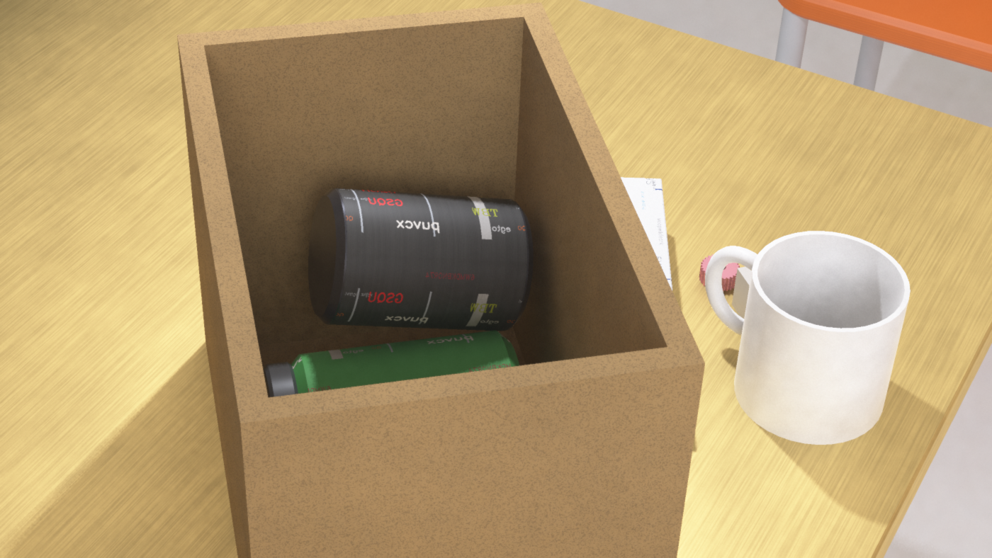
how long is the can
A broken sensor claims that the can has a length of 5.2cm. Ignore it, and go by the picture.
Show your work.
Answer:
Depth ≈ 99.2 cm
Opposite edges: (308, 255), (532, 264)
Span in pixels = √((532 − 308)² + (264 − 255)²) = 224 px
Focal length ≈ 1820 px
Actual span = depth × span in pixels ÷ focal length = 99.2 × 224 ÷ 1820 = 12.2 cm
